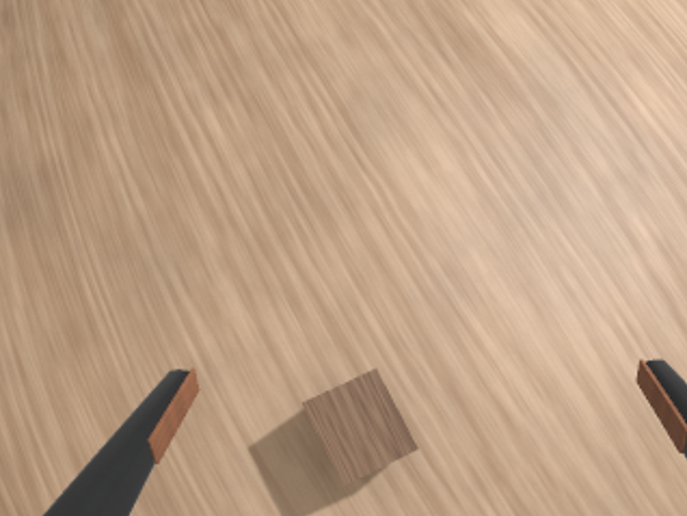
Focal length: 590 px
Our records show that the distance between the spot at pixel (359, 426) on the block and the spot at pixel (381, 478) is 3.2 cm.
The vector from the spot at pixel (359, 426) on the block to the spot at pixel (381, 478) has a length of 3.2 cm.
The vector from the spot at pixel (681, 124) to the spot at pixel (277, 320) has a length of 19.5 cm.
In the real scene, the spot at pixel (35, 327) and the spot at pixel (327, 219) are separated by 11.7 cm, point to point.
